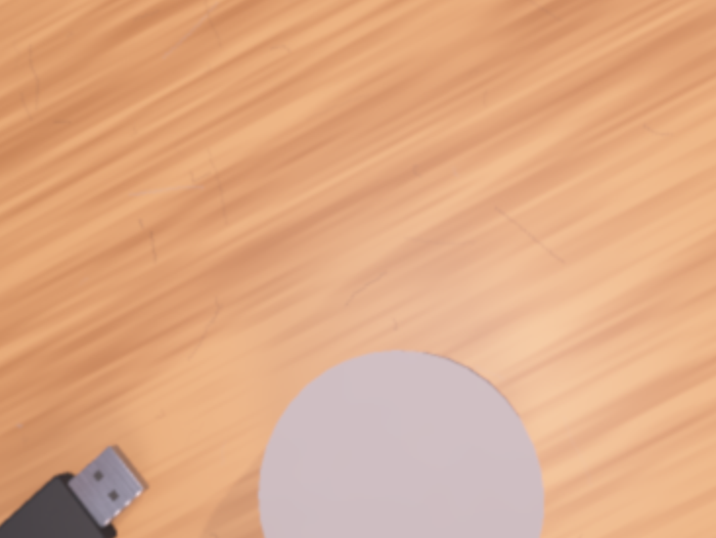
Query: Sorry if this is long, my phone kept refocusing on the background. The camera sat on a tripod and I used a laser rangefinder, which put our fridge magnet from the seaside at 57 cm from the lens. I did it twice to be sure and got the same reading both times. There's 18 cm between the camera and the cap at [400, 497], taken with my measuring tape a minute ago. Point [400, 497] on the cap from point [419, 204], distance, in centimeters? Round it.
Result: Around 6 cm
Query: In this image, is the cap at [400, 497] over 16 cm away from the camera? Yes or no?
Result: Yes
